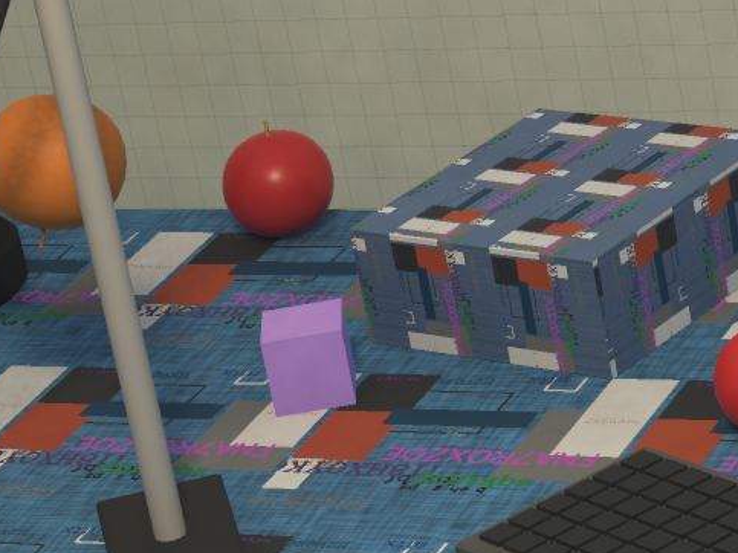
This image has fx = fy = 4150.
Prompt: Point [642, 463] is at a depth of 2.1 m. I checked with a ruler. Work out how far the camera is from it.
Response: The scene depth at point [642, 463] is 2.1 m.

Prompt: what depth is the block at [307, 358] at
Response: Measured from the camera, the block at [307, 358] is 2.3 m away.

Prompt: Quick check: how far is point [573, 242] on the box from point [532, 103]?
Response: Between point [573, 242] on the box and point [532, 103], the distance is 0.5 m.

